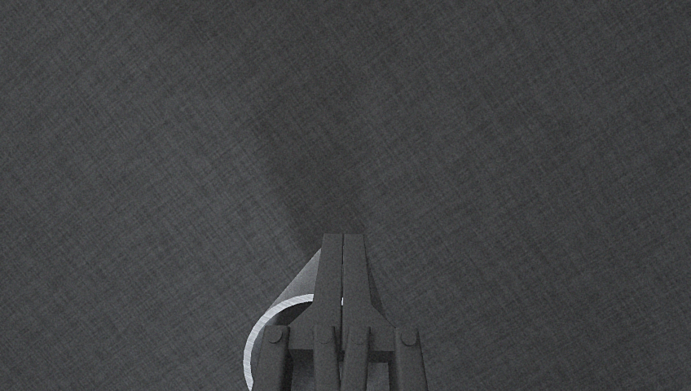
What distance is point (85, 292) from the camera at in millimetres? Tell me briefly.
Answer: Estimated at 239 millimeters.
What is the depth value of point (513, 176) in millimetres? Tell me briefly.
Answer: That's 207 millimeters.
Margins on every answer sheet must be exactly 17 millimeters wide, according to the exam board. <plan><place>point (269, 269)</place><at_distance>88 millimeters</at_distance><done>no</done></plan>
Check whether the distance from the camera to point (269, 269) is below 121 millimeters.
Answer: No.
